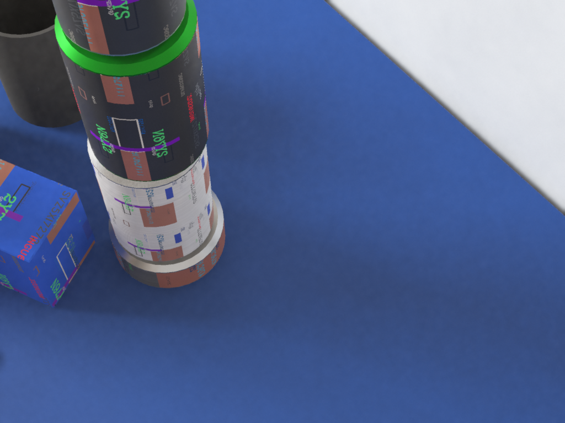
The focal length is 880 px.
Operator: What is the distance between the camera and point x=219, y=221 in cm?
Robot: 64.8 centimeters.
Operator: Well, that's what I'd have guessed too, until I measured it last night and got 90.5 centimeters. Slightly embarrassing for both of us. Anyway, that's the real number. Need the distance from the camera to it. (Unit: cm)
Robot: 90.5 centimeters.
